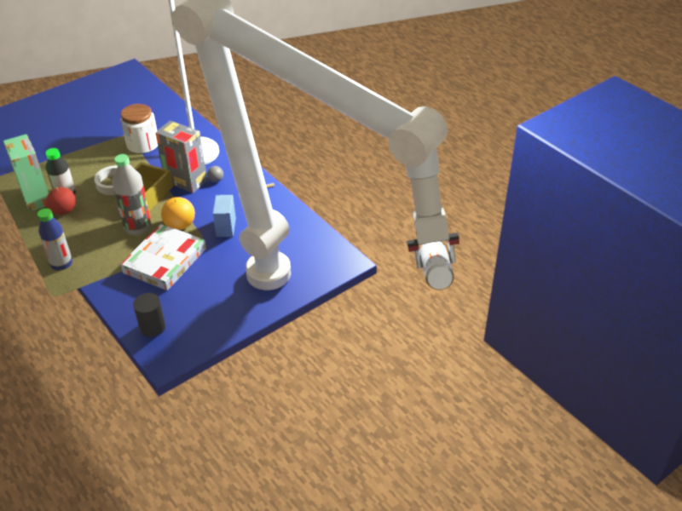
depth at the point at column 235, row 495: 2.5 m.
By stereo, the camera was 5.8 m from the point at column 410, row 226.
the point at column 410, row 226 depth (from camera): 5.8 m.
